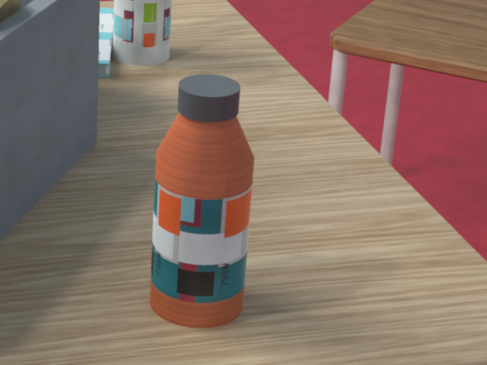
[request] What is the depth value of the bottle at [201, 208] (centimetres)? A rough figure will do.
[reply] About 63 cm.
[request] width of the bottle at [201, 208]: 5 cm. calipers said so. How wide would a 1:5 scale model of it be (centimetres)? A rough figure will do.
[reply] It works out to 1 cm.
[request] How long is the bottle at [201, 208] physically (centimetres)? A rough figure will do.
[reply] 14 cm end to end.
